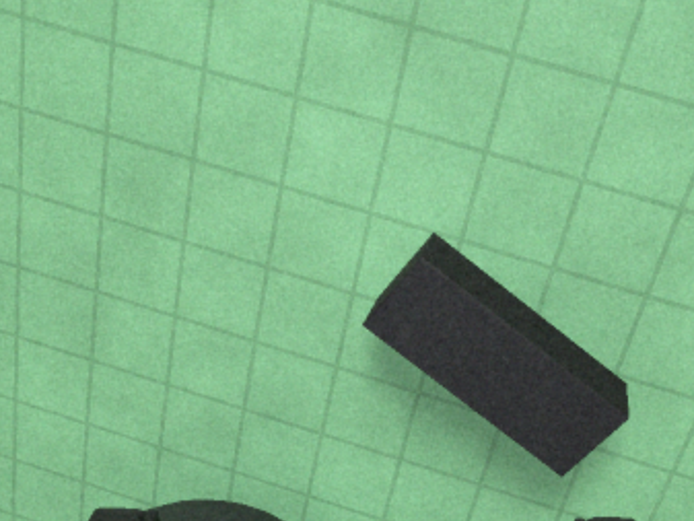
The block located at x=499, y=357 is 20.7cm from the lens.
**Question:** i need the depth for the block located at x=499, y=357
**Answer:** 20.7cm

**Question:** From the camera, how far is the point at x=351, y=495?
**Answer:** 26.9cm

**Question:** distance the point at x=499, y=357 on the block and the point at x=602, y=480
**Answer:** 6.7cm

